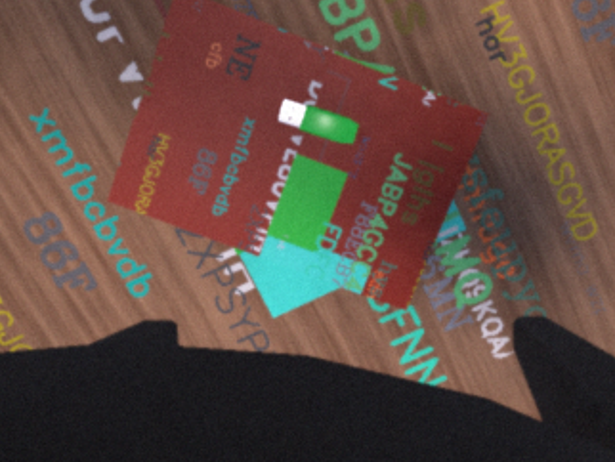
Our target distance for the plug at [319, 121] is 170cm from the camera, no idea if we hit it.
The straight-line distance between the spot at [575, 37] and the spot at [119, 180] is 27cm.
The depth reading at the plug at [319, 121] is 29.4cm.
